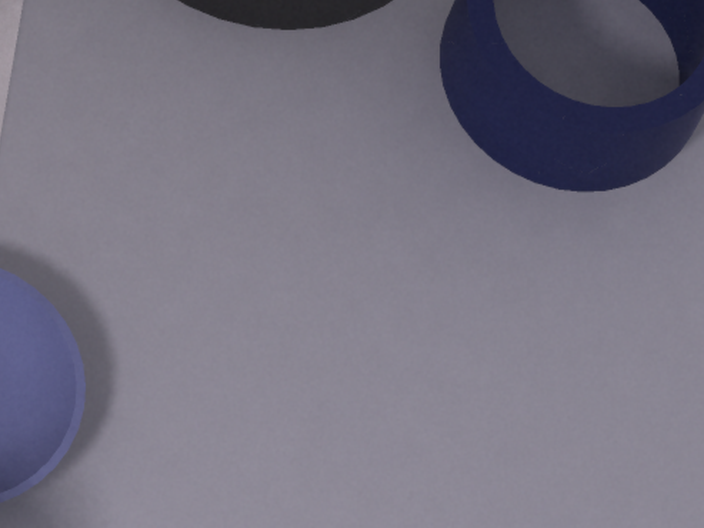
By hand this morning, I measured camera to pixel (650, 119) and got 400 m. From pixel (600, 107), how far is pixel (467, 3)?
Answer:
about 0.06 m
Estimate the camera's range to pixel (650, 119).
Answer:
Roughly 1.72 m. The 400 m figure must have the wrong number or unit.
